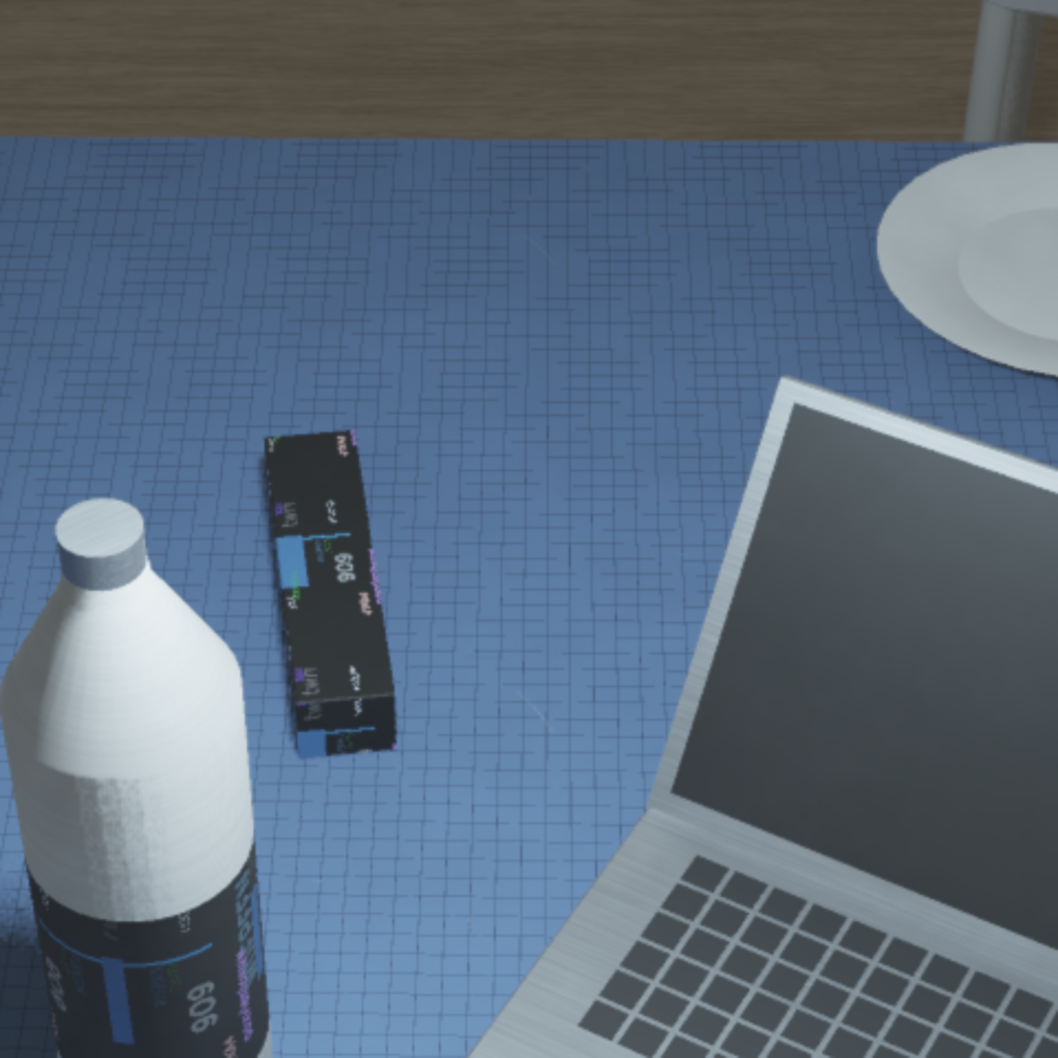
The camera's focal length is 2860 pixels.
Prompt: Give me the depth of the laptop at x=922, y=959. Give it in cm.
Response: 122.3

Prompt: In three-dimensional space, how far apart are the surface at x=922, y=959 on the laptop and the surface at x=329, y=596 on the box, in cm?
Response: 33.1

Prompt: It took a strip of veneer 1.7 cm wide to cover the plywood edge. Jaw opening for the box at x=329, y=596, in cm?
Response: 4.7

